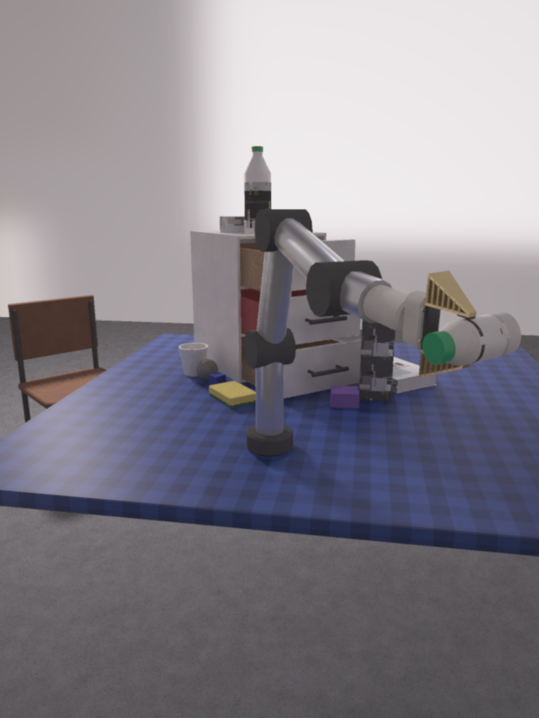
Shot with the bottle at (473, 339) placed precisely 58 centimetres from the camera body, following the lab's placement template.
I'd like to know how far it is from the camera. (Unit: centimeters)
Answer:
58 centimetres
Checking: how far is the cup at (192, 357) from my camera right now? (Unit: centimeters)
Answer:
167.6 centimetres
